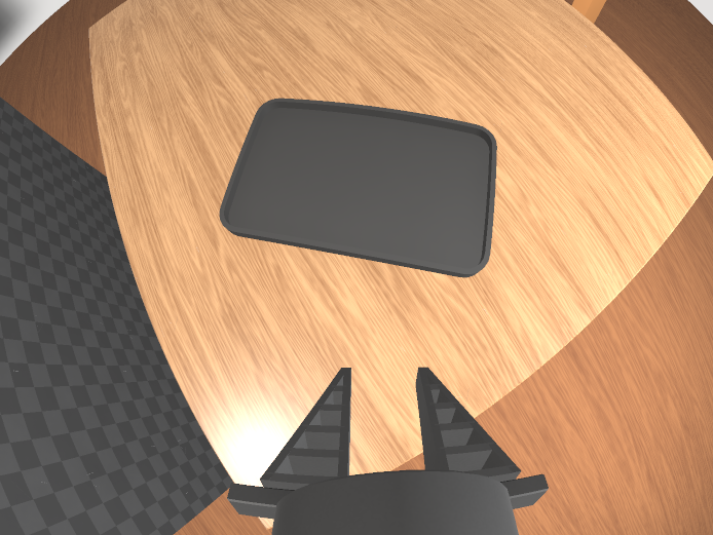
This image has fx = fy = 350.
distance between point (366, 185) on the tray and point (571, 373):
43.7 inches
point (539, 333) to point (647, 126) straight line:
13 inches
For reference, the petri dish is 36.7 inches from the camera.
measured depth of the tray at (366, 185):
12 inches
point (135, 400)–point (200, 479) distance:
7.9 inches
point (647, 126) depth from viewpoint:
12.3 inches
